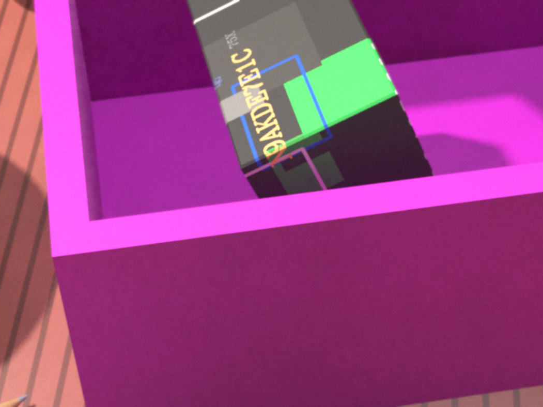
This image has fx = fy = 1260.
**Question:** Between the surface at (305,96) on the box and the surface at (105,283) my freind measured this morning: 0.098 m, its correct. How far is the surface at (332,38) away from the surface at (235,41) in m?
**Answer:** 0.042 m.

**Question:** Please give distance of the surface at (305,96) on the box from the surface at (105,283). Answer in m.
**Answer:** 0.098 m.

